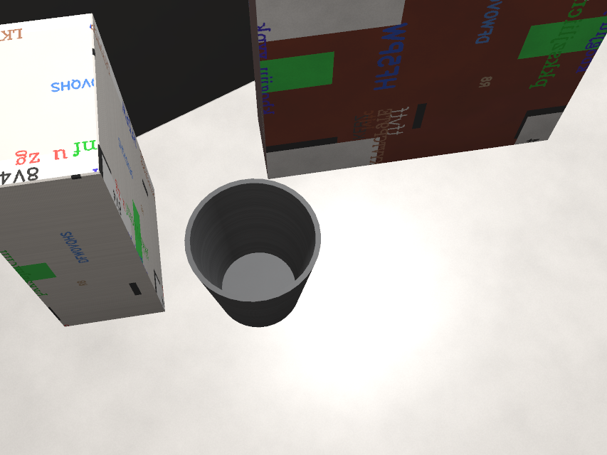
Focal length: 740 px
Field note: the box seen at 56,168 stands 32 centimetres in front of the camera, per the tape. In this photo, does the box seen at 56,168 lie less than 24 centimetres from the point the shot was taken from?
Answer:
No
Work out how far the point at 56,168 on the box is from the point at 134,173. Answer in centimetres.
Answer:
It comes to 11 centimetres.
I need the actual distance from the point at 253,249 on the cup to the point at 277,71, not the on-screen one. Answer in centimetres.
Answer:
I get 13 centimetres.
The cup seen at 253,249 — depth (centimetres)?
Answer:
Depth: 49 centimetres.
